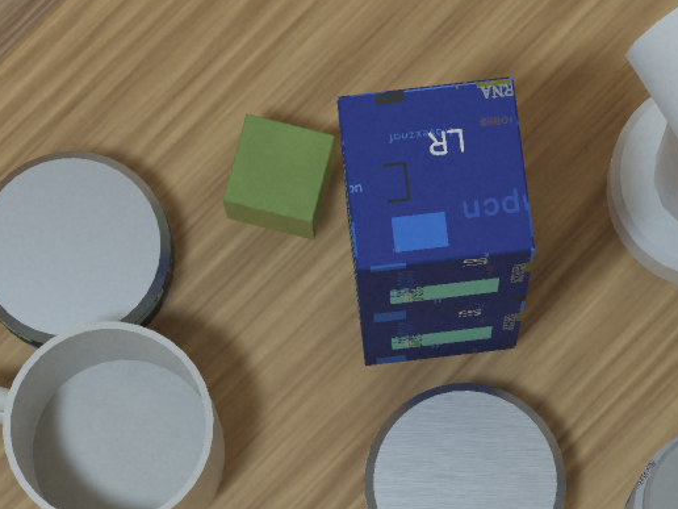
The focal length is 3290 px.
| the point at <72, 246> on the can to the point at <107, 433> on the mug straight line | 0.08 m |
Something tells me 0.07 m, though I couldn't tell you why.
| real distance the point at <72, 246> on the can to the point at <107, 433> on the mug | 0.08 m |
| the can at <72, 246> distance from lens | 1.4 m |
